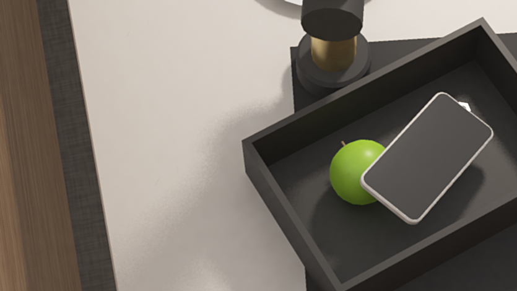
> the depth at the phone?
The camera sees the phone at a depth of 1.46 meters.
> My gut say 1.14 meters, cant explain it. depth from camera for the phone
Seen from the camera, the phone lies at a depth of 1.46 meters.
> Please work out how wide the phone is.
In reality, the phone is 0.08 meters wide.
